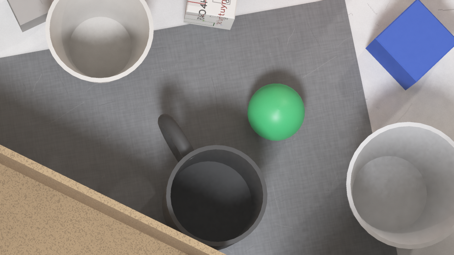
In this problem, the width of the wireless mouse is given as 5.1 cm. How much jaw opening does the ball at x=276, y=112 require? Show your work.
Distance ≈ 110.7 cm
Edge pixels: (247, 112), (304, 112)
Size in pixels = 304 − 247 = 57 px
Focal length ≈ 1500 px
Physical size = distance × size in pixels ÷ focal length = 110.7 × 57 ÷ 1500 = 4.2 cm
